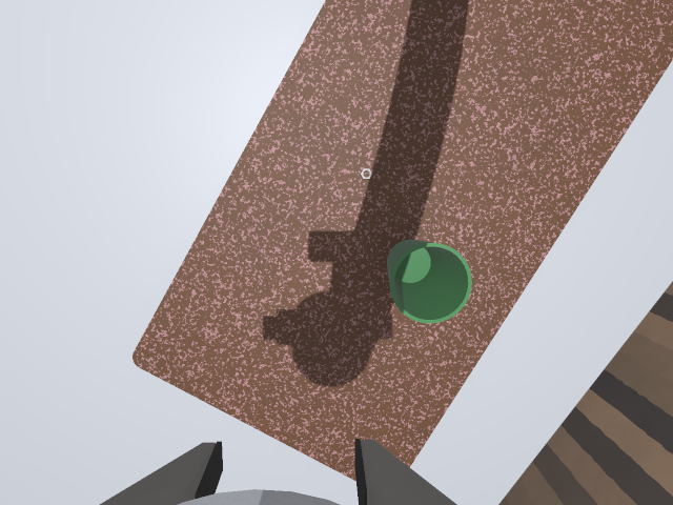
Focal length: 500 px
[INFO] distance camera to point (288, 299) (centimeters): 50.3
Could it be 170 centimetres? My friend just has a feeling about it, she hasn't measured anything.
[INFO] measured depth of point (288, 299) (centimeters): 50.3
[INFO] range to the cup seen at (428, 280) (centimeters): 48.5
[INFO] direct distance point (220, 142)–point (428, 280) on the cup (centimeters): 24
